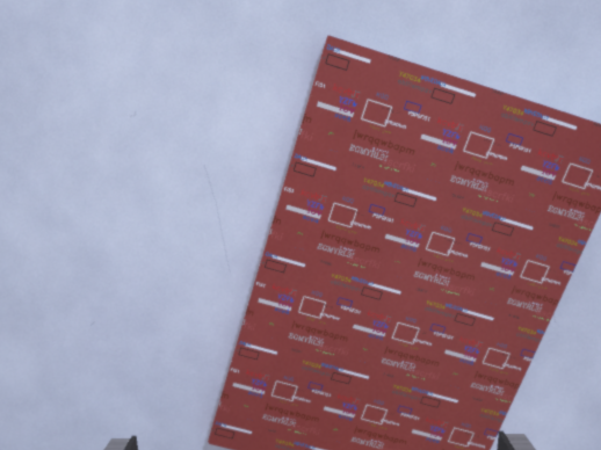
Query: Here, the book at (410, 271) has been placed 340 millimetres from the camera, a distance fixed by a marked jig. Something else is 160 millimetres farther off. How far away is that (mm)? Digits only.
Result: 500
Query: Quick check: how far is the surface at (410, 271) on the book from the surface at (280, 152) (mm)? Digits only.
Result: 125
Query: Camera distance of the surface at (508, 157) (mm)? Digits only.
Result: 318
